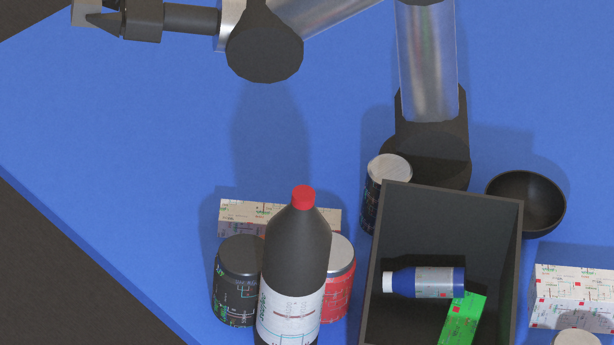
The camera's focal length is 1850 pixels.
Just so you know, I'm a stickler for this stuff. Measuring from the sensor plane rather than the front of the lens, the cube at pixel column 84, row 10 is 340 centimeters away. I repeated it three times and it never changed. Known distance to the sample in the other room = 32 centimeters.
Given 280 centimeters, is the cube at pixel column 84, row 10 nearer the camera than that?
No.
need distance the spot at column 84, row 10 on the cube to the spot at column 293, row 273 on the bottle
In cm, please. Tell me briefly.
65 centimeters
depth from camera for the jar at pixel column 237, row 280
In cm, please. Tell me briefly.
334 centimeters from the camera.
